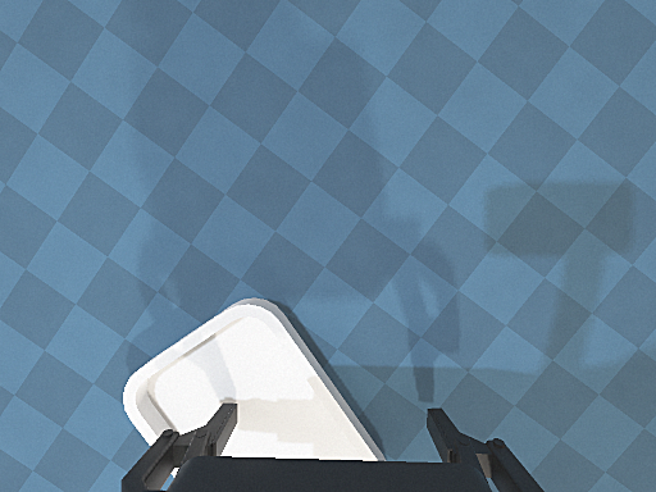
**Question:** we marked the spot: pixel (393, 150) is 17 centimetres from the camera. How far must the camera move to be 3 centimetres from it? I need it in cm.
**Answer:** Going by the figure you gave, it's 14 centimetres.

